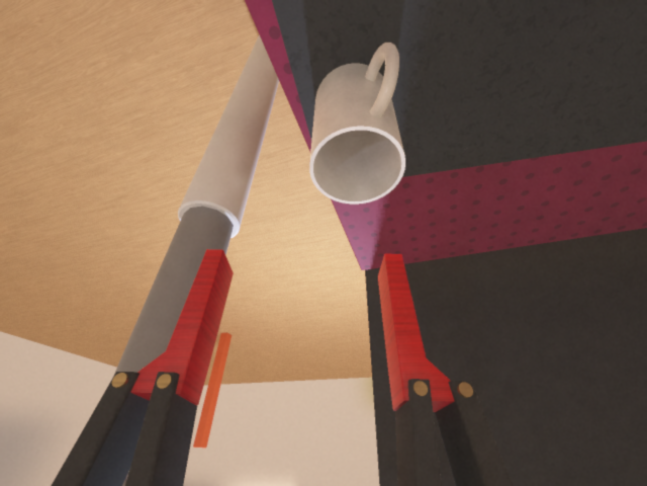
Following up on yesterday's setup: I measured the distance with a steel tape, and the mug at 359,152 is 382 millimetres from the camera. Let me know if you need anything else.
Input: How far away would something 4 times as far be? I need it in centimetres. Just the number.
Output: 152.8
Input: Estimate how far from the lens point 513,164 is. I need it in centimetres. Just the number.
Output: 44.3
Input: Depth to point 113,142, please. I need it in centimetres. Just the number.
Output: 146.7
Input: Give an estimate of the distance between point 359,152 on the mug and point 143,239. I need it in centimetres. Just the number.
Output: 221.1
